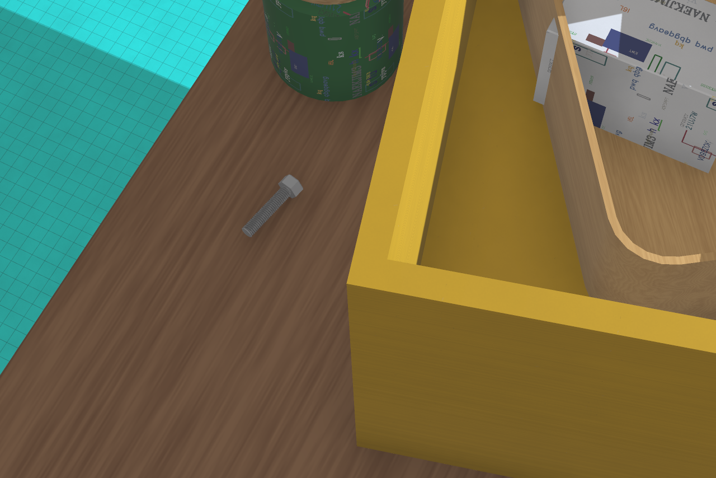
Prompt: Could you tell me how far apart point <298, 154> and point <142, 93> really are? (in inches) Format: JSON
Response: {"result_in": 33.9}

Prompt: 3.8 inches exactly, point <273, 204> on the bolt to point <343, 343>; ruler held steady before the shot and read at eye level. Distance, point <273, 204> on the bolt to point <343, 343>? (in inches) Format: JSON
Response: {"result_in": 3.8}

